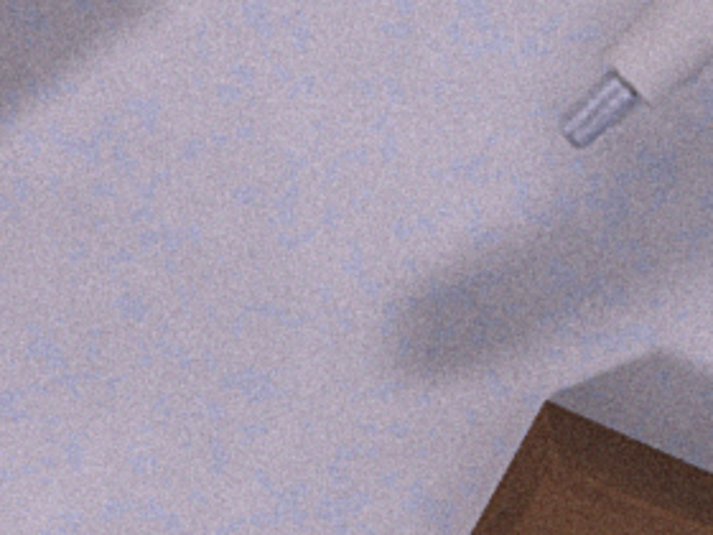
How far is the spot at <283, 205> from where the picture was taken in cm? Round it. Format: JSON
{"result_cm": 14}
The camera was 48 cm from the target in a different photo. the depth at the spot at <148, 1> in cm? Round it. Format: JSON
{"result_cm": 13}
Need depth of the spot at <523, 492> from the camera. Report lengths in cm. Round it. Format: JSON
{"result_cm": 13}
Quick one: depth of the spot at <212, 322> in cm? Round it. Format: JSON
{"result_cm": 14}
